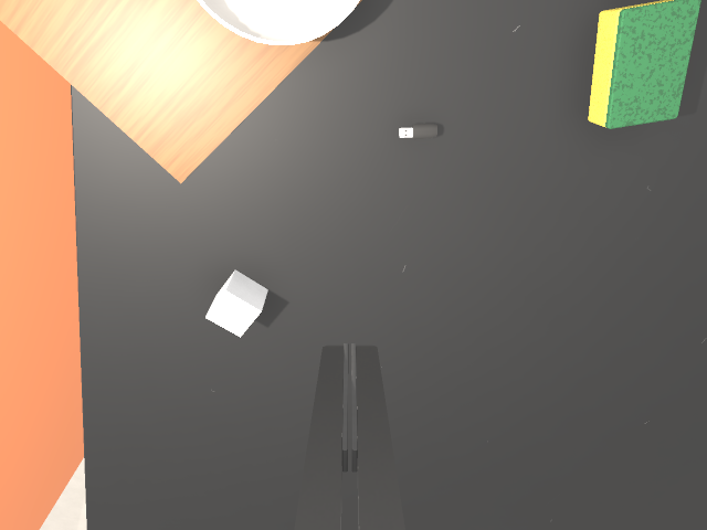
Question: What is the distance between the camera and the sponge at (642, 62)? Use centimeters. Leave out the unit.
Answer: 33.4

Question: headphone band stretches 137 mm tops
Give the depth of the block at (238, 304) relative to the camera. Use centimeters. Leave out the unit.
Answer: 43.1

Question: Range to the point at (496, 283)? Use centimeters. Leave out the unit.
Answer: 47.2

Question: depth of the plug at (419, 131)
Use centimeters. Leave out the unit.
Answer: 38.1

